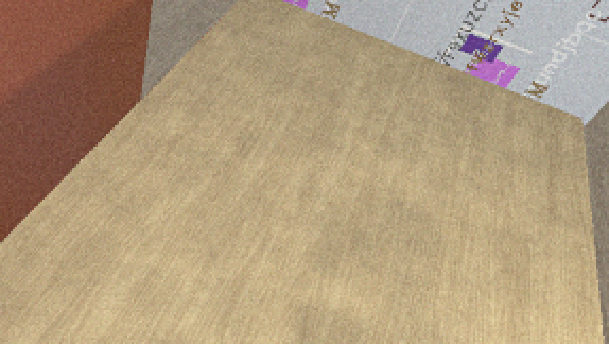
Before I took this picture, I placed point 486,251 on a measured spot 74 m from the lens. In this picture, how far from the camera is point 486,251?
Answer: That 74 m doesn't fit this picture. I'd estimate 74.1 cm.
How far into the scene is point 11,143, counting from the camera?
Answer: 82.4 cm
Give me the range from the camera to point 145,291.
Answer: 51.5 cm
